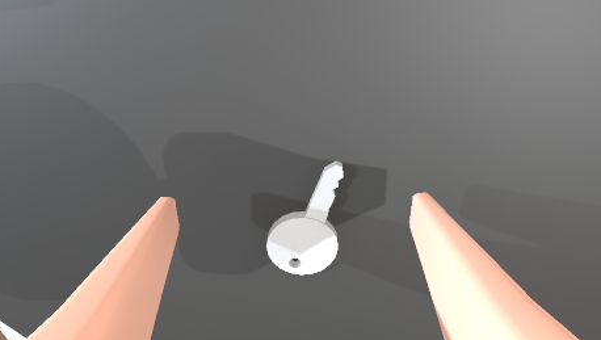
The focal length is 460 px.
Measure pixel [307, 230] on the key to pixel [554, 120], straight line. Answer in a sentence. Measured point to point, pixel [307, 230] on the key and pixel [554, 120] are 84 millimetres apart.
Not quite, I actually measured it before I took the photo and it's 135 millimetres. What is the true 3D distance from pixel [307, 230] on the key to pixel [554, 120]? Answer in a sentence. The segment joining pixel [307, 230] on the key and pixel [554, 120] has a length of 135 millimetres.
